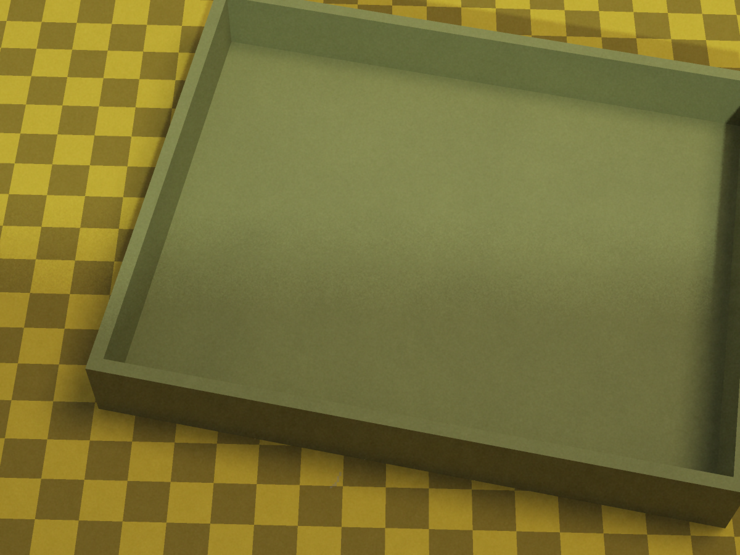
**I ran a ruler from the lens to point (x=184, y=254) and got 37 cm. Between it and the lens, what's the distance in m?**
0.37m

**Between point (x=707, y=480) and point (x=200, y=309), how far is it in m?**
0.135m

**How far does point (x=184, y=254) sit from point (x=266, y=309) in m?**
0.028m

